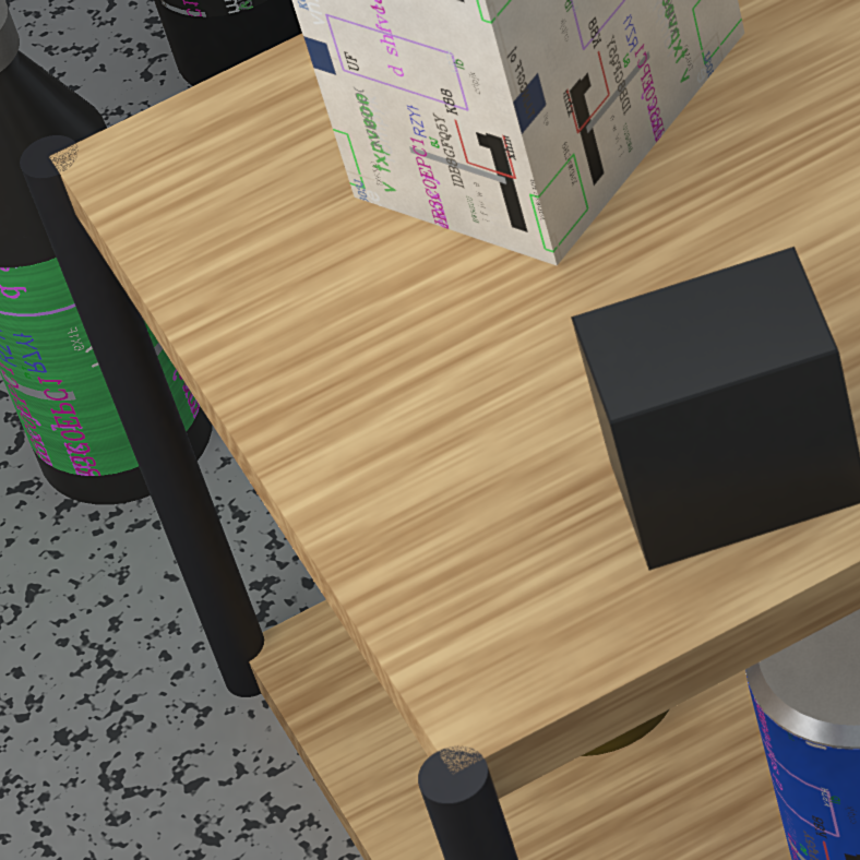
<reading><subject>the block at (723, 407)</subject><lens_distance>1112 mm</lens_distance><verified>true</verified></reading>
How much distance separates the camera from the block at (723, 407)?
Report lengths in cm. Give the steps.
Distance = 111.2 cm (as stated)
So the depth is 111.2 cm.
